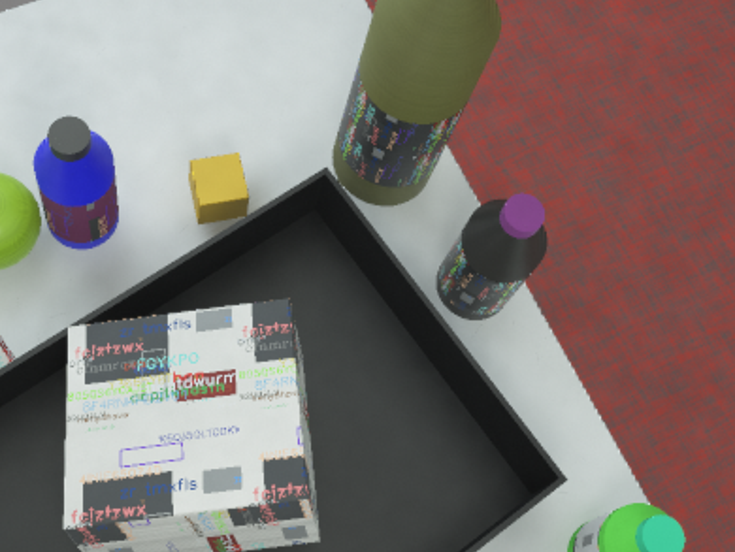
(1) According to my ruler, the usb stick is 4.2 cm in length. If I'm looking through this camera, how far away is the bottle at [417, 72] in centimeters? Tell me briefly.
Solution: Somewhere near 80.2 cm.
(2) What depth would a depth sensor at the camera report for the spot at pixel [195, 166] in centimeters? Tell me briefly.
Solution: Close to 95.3 cm.
